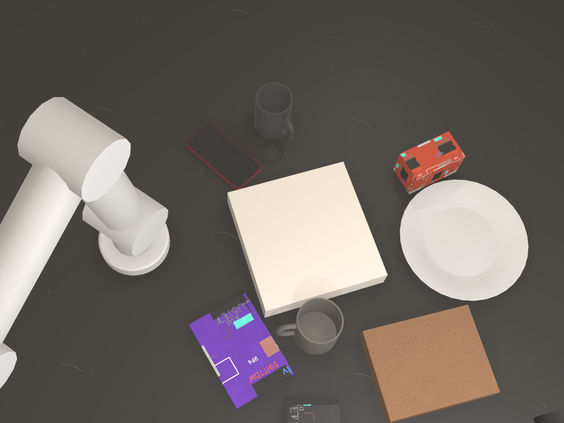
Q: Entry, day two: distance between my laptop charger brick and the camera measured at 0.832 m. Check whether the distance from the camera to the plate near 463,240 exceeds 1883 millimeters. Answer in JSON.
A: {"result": false}
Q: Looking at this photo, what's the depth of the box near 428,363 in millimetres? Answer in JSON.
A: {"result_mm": 1408}
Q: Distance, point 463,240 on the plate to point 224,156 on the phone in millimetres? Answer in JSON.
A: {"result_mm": 527}
